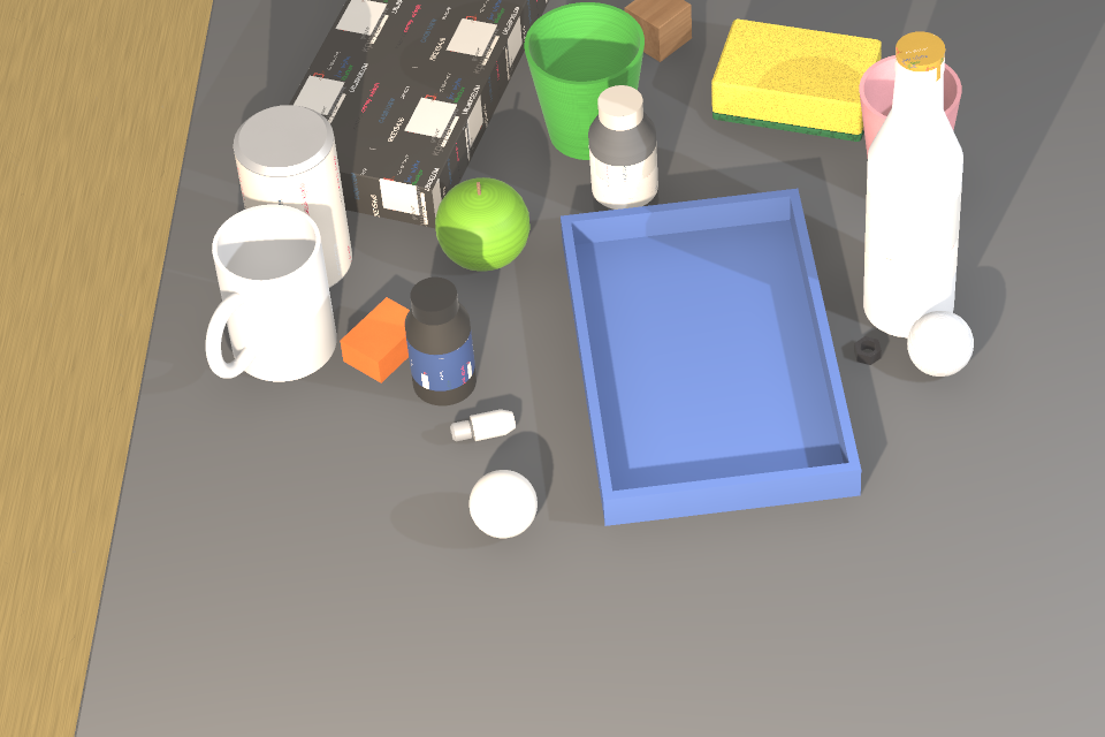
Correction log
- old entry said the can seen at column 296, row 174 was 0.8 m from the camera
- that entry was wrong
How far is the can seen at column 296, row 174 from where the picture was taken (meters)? 1.97 m
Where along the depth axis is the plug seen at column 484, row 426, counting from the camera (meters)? 1.96 m
